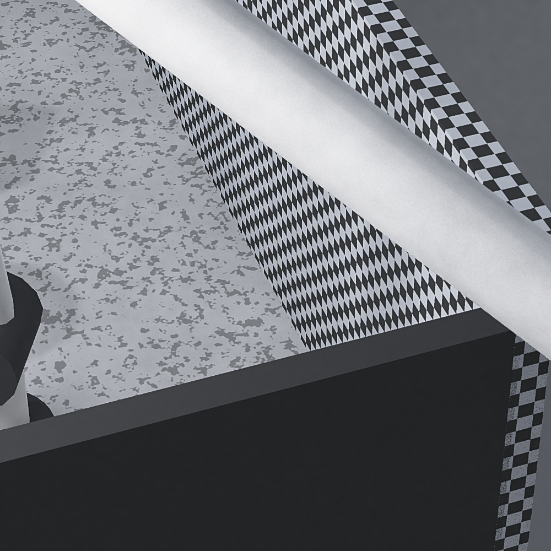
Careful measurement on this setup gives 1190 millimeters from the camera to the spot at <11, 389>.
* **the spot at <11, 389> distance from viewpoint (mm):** 1190
